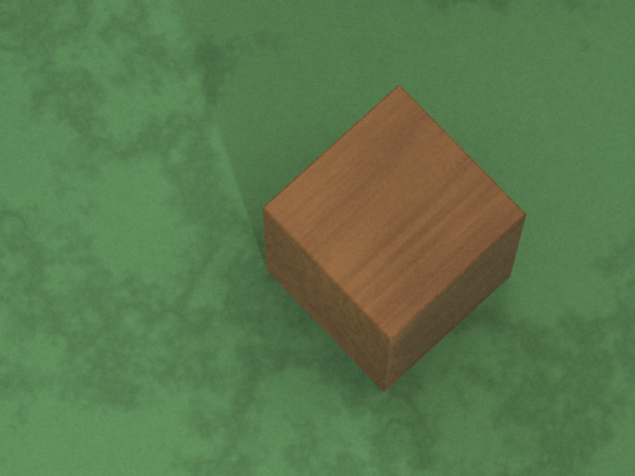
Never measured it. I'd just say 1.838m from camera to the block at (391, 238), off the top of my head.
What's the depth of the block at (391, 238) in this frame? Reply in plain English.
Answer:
Maybe 0.718m.
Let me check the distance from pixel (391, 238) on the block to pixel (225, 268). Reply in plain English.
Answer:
It comes to 0.073m.
